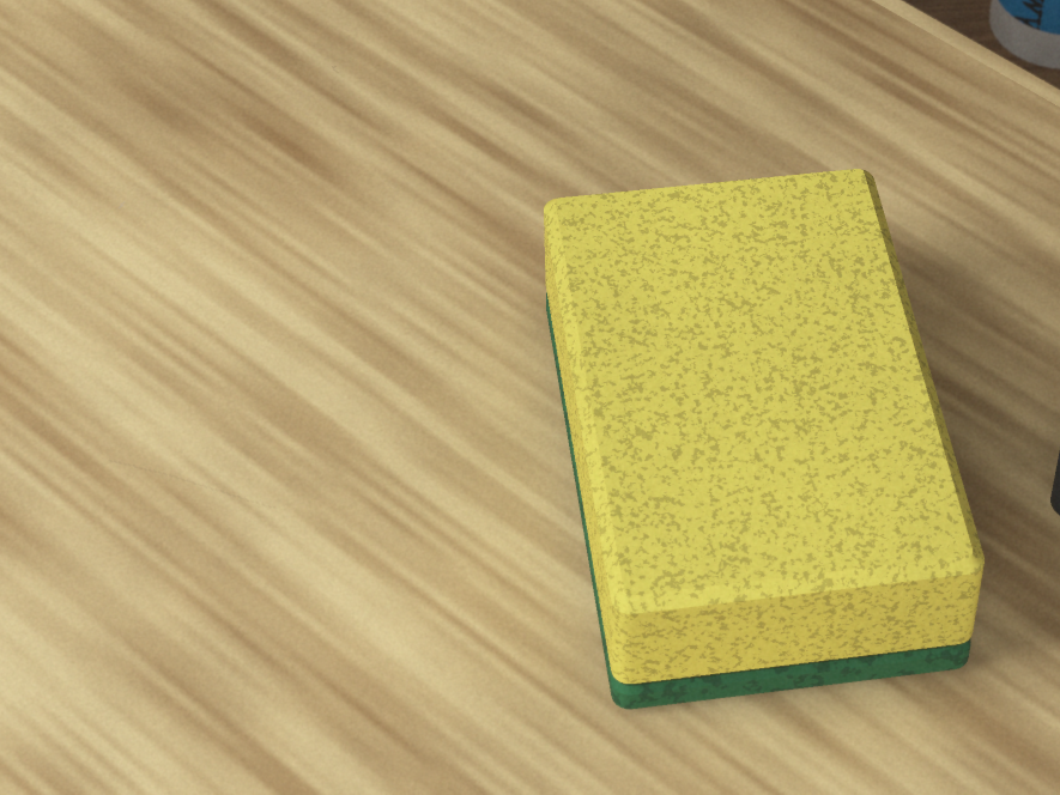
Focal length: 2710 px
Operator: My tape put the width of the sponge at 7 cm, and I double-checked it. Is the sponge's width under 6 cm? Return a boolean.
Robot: false
